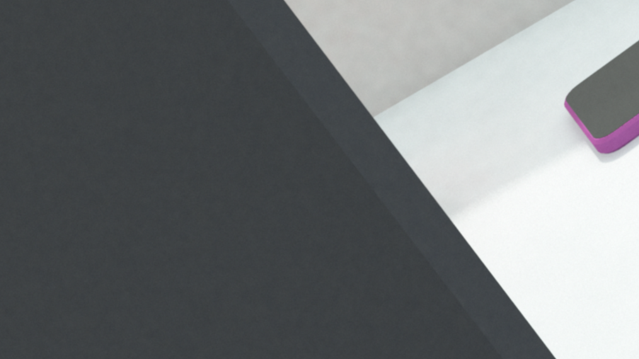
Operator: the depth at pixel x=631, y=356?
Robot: 104.3 cm
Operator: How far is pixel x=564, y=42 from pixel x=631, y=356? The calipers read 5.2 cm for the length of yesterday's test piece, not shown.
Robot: 32 cm
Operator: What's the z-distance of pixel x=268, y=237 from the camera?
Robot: 66.6 cm
